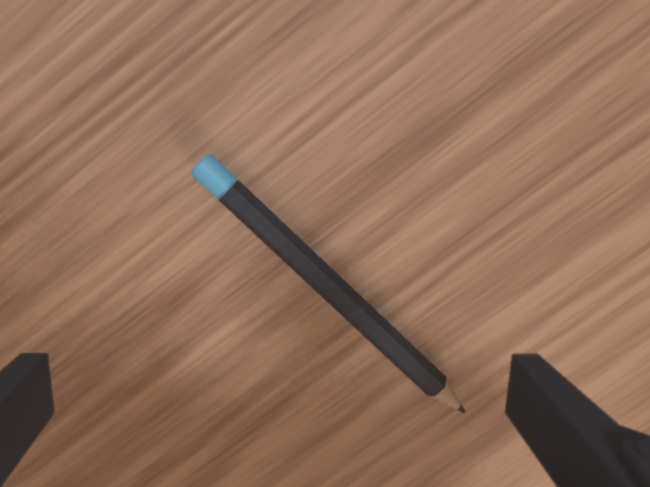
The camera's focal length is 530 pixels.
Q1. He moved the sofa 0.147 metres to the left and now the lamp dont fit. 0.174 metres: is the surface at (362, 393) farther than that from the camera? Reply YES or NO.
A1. YES.

